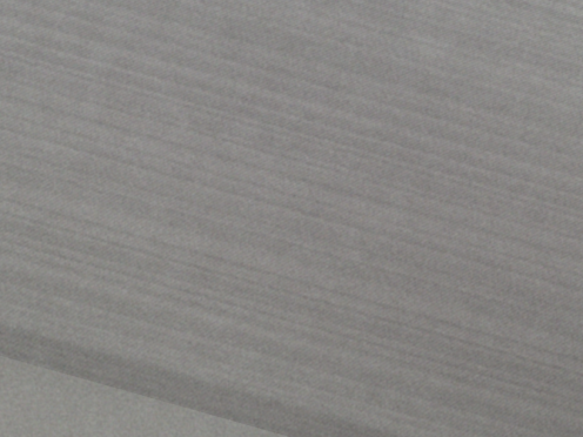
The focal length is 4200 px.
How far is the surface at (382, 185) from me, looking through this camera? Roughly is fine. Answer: Close to 51 centimetres.
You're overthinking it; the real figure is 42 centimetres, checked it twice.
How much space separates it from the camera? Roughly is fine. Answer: 42 centimetres from the camera.
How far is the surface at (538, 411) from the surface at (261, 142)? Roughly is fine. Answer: It comes to 4 centimetres.
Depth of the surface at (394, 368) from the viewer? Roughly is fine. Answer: The camera is 44 centimetres from the surface at (394, 368).
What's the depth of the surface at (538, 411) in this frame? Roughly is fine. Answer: It's 44 centimetres away.
